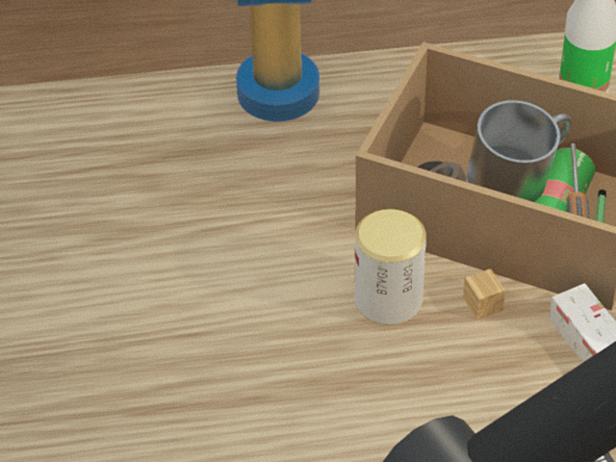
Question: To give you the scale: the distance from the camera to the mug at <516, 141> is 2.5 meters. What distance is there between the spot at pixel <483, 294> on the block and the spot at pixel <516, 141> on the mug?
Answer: 0.27 meters.

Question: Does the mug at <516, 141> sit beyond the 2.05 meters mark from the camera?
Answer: Yes.

